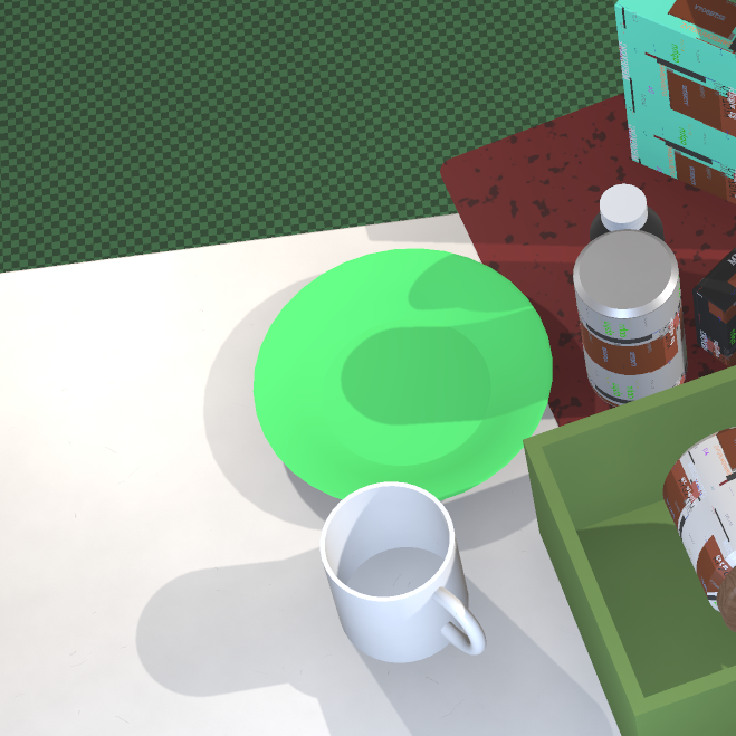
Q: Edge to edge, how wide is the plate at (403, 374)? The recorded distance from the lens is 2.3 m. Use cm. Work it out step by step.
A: Distance ≈ 230.0 cm (given)
Edge pixels: (255, 370), (551, 377)
Apparent size = √((551 - 255)² + (377 - 370)²) = 296 px
Focal length ≈ 3600 px
True size = distance · apparent size / focal length = 230.0 · 296 / 3600 = 18.9 cm
